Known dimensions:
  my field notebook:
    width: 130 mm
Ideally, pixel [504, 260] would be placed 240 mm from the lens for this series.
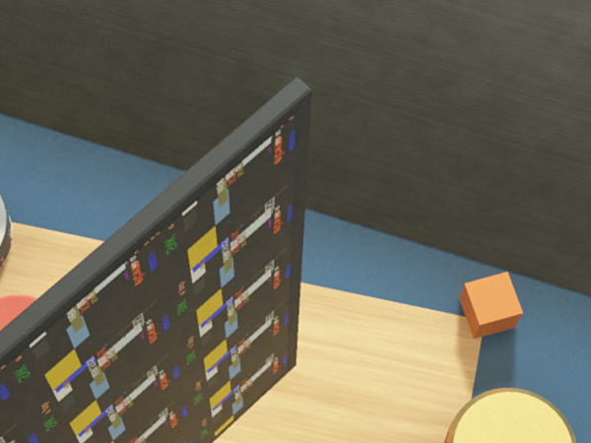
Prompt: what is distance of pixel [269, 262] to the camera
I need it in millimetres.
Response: Close to 664 mm.

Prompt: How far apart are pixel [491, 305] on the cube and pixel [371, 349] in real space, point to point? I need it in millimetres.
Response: Around 87 mm.

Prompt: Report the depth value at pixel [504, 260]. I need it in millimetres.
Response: It's roughly 1642 mm from the lens.

